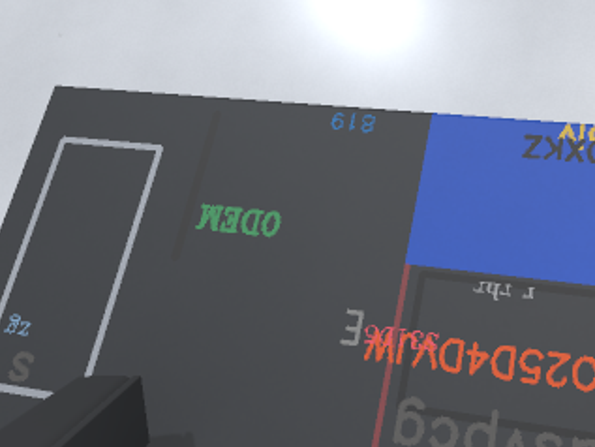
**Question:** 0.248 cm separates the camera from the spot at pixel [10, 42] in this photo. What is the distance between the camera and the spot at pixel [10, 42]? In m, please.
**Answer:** It looks closer to 0.248 meters, so I'd double-check that 0.248 cm.

